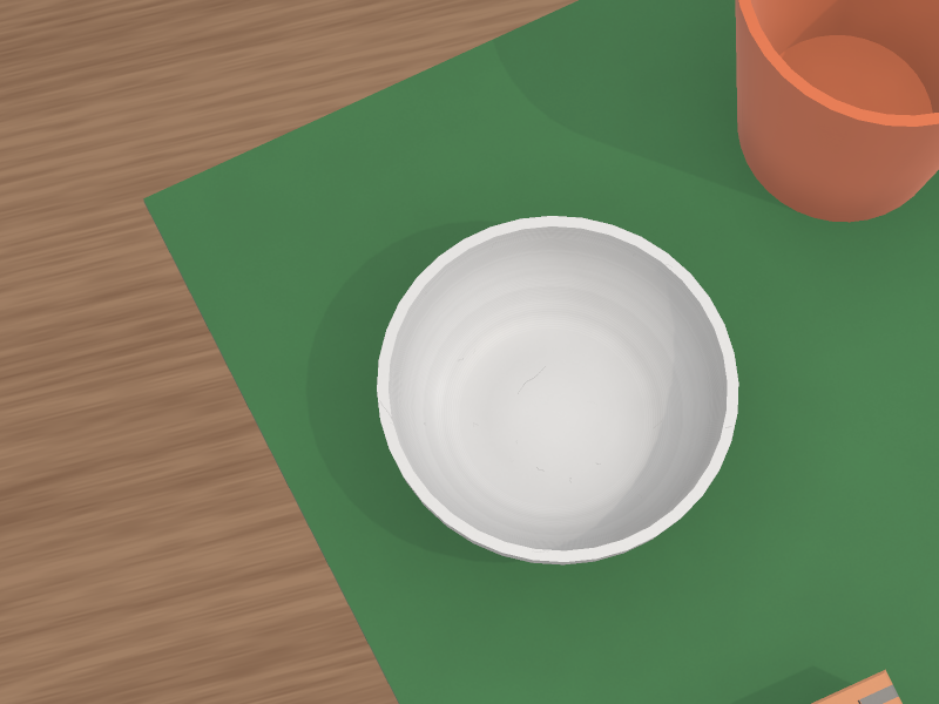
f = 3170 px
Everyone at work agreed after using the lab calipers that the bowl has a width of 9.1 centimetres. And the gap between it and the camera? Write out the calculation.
Physical size = 9.1 cm (from the question)
Endpoints: (399, 468), (716, 310)
Size in pixels = √((716 − 399)² + (468 − 310)²) = 354 px
Depth = focal length × physical size / size in pixels = 3170 × 9.1 / 354 = 81.5 cm
